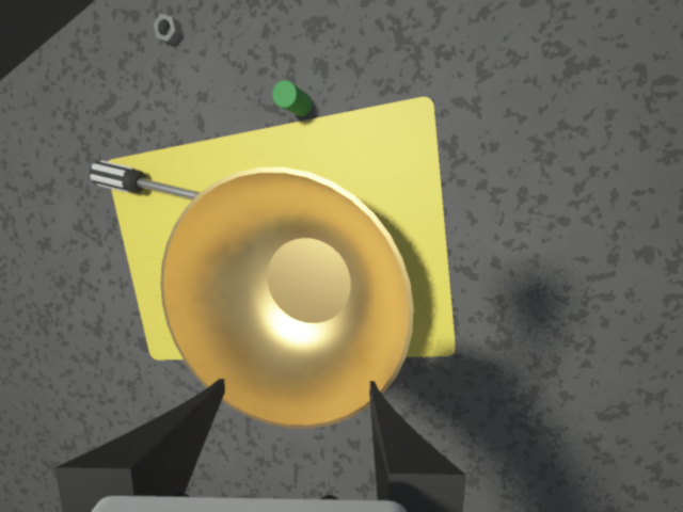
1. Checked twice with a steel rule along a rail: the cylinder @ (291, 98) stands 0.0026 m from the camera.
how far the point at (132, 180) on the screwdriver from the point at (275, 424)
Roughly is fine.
Just about 0.25 m.
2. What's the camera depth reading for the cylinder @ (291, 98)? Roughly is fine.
I think there's been a mix-up: it looks like 0.27 m, not 0.0026 m.
